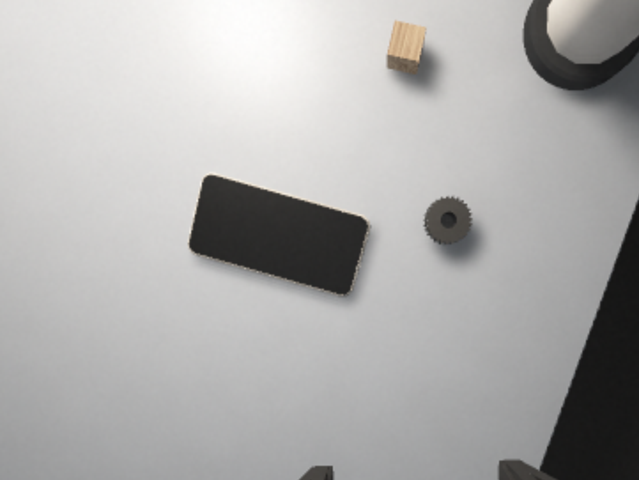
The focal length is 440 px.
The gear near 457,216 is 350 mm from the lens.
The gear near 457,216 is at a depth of 350 mm.
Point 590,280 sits 347 mm from the camera.
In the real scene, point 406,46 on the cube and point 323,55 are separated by 72 mm, point to point.
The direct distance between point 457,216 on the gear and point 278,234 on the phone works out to 150 mm.
